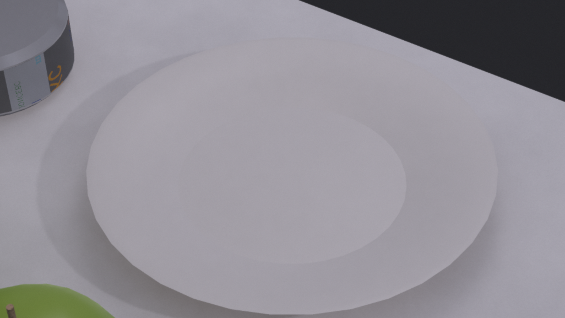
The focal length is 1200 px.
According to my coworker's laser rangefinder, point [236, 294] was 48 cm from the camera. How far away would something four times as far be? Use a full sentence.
That would be 192 cm.

